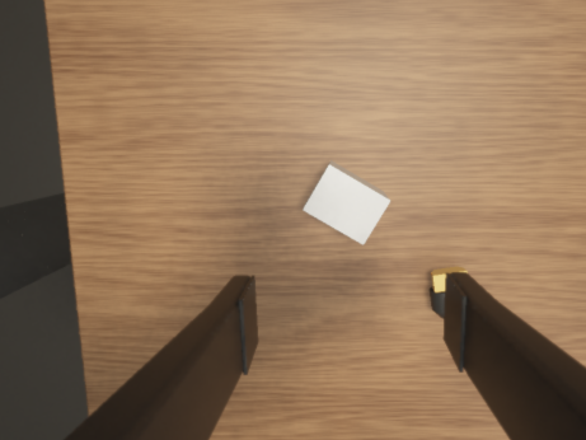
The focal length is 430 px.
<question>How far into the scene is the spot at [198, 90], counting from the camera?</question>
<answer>27.7 centimetres.</answer>
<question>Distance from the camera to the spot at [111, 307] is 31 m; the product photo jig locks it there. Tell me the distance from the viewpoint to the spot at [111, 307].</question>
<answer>That 31 m doesn't fit this picture. I'd estimate 31.4 centimetres.</answer>
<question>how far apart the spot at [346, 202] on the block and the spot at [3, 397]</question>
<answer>144.7 centimetres.</answer>
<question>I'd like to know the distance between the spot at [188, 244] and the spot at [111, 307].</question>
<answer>7.1 centimetres.</answer>
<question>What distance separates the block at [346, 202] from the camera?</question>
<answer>24.2 centimetres.</answer>
